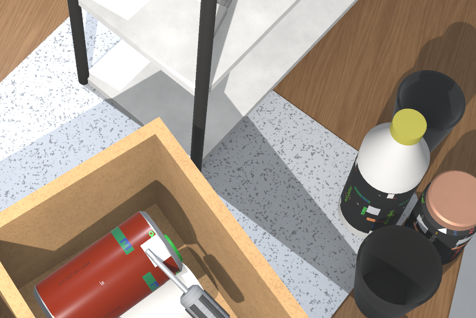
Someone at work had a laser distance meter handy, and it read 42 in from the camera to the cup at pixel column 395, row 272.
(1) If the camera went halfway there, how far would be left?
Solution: 21 in
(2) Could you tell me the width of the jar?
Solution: 2.4 in
